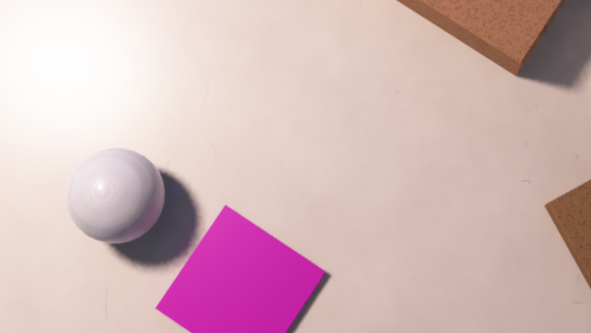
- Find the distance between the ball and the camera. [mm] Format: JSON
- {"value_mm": 640}
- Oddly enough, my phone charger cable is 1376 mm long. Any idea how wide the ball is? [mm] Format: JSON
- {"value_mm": 56}
